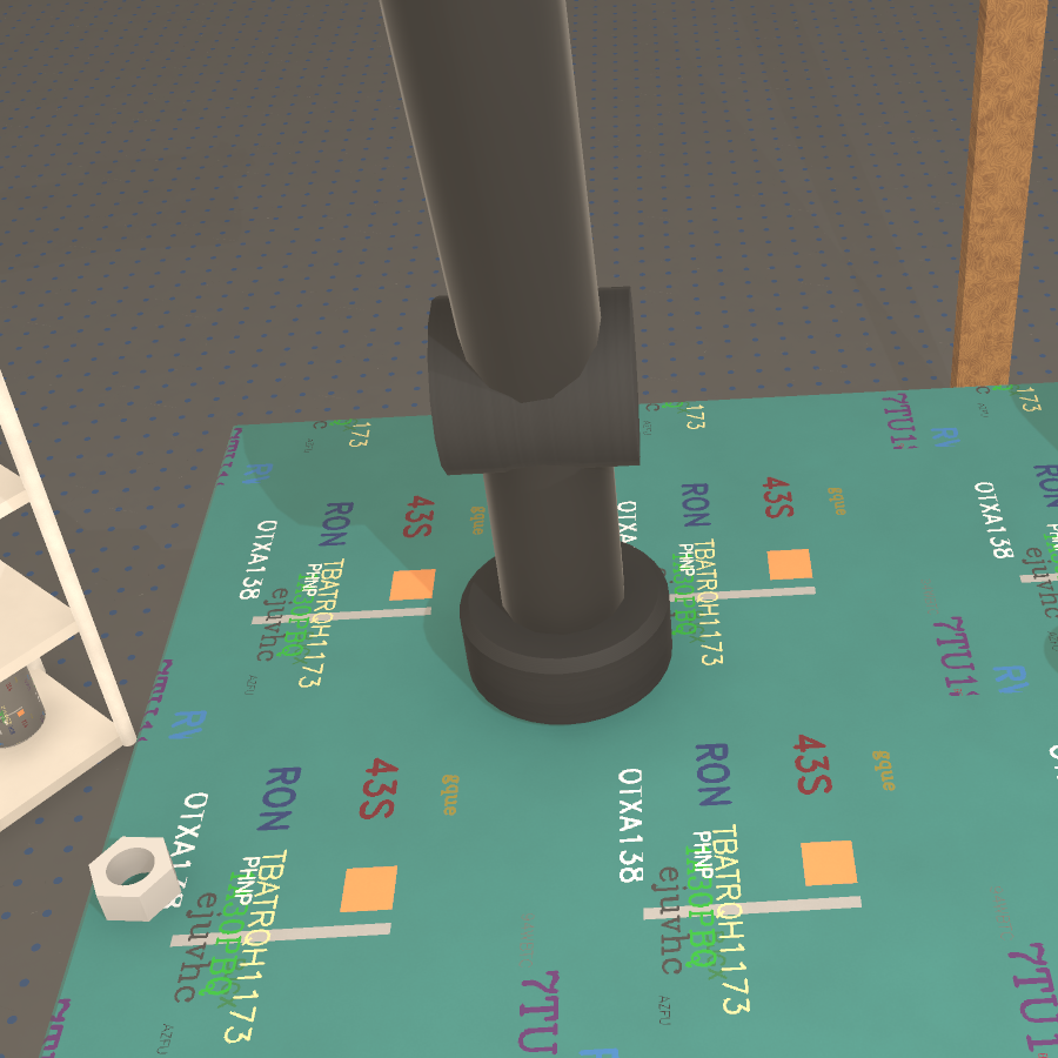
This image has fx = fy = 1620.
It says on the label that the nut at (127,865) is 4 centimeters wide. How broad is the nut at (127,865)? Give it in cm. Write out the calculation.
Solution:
Actual size ≈ 4.0 cm (as stated)
No estimate is needed, so the answer is 4.0 cm.
